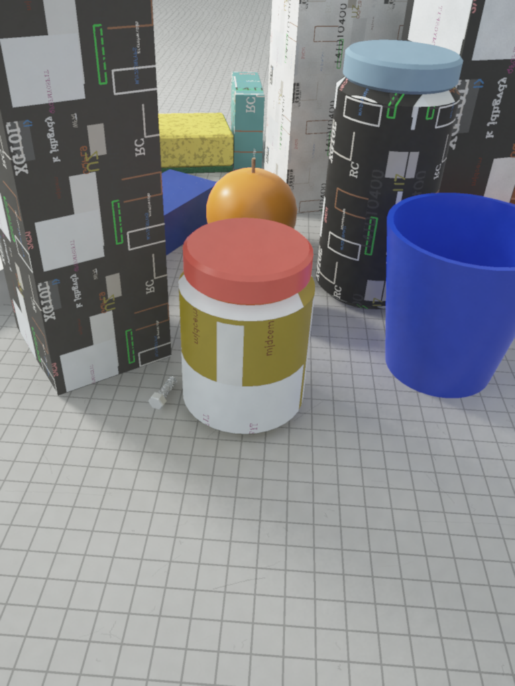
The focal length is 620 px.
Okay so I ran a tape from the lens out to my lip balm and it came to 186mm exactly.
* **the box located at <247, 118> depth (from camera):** 580mm
